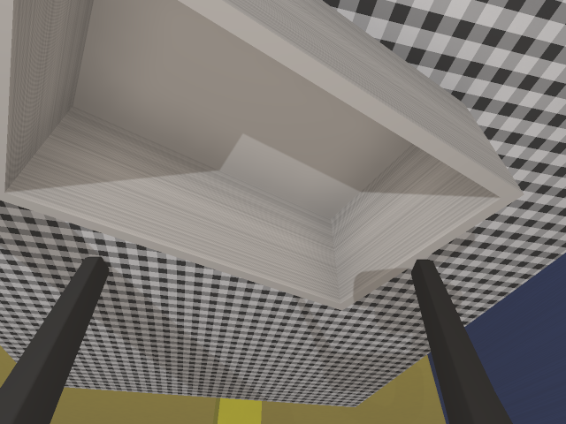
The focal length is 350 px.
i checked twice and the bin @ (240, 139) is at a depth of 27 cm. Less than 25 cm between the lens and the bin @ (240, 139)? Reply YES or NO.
NO
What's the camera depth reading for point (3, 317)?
50 cm
